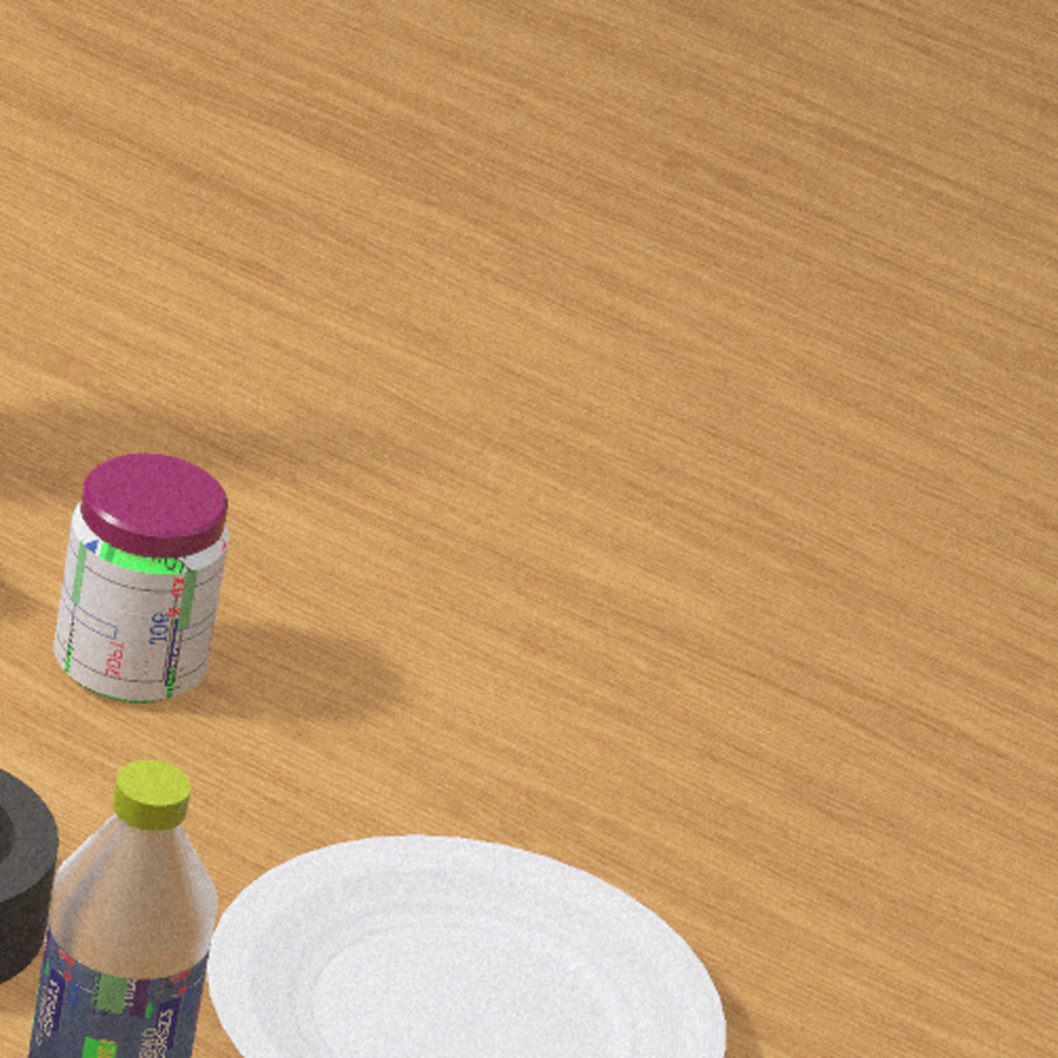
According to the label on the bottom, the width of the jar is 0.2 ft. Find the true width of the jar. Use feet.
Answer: 0.2
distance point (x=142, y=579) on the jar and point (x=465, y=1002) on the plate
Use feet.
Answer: 0.7
